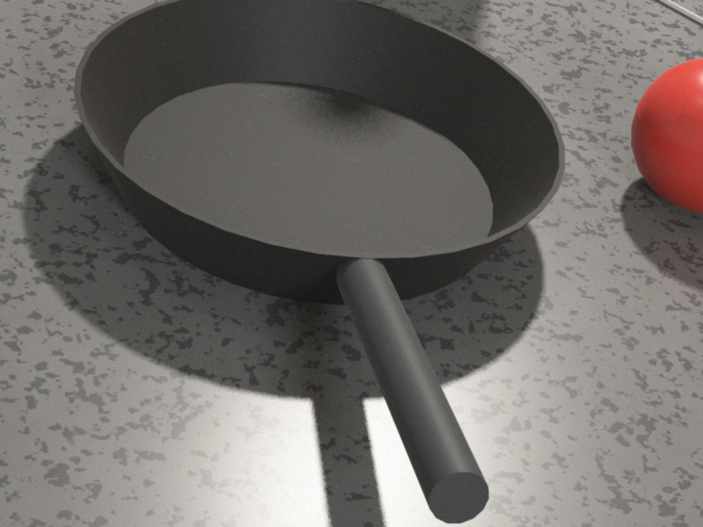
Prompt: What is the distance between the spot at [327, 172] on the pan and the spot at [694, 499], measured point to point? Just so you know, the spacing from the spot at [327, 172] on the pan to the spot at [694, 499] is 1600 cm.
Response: That 1600 cm doesn't fit this picture. I'd estimate 25.7 cm.

